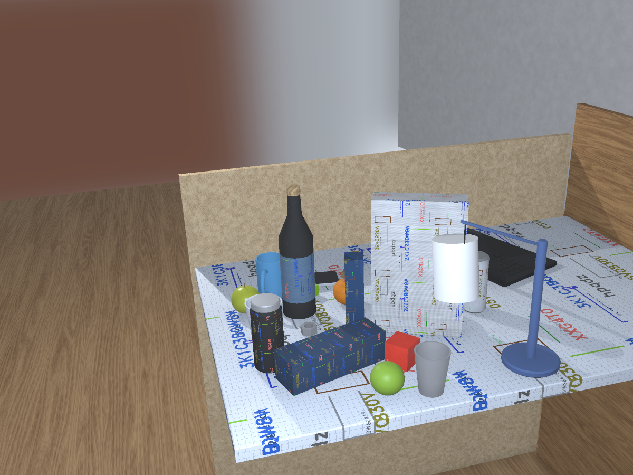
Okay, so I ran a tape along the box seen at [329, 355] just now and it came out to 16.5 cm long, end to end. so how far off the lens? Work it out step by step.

True size = 16.5 cm (from the question)
Edge pixels: (275, 375), (385, 335)
Apparent size = √((385 - 275)² + (375 - 335)²) = 117 px
Focal length ≈ 650 px
Depth = focal length × true size / apparent size = 650 × 16.5 / 117 = 91.7 cm
